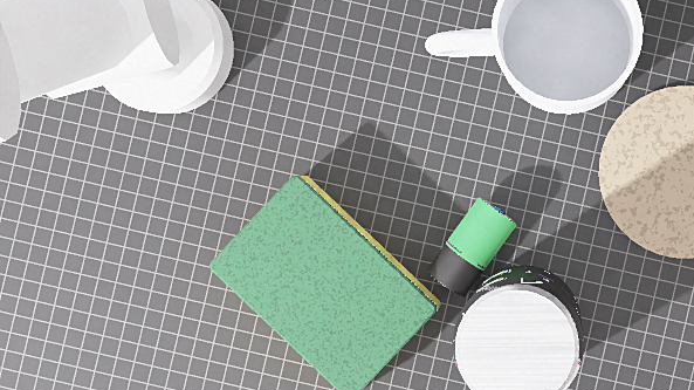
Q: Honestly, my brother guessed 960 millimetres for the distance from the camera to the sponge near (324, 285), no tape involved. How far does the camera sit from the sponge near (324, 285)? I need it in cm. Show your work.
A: True size ≈ 7.2 cm
Endpoints: (278, 334), (370, 237)
Size in the image = √((370 - 278)² + (334 - 237)²) = 134 px
Focal length ≈ 1550 px
Depth = focal length · true size / size in the image = 1550 · 7.2 / 134 = 83.3 cm
